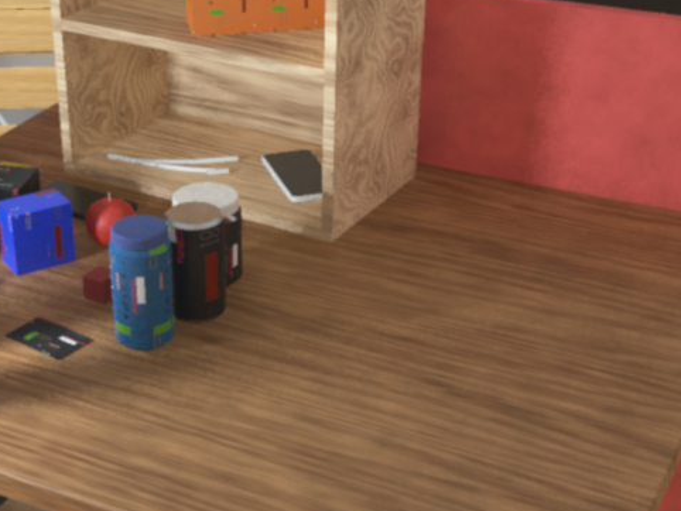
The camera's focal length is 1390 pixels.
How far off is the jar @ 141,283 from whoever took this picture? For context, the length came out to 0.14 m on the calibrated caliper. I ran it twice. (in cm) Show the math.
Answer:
Actual size ≈ 14.0 cm (your figure)
Endpoints: (137, 215), (146, 349)
Apparent size = √((146 - 137)² + (349 - 215)²) = 134 px
Depth = focal length × actual size / apparent size = 1390 × 14.0 / 134 = 145.2 cm
